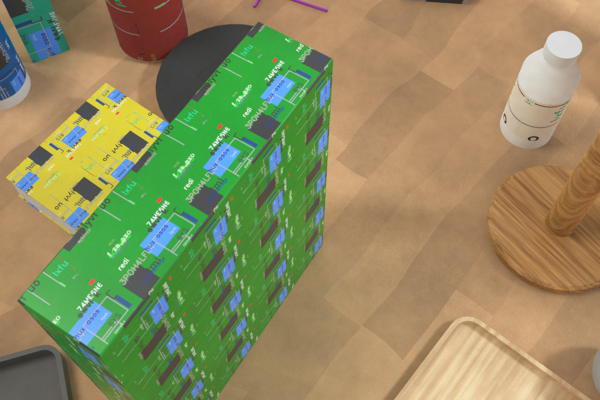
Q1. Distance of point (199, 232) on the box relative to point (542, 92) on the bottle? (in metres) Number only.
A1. 0.39

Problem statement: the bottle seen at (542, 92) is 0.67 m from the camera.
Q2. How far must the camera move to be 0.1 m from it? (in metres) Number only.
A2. 0.57

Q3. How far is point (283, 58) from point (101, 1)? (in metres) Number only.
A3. 0.45

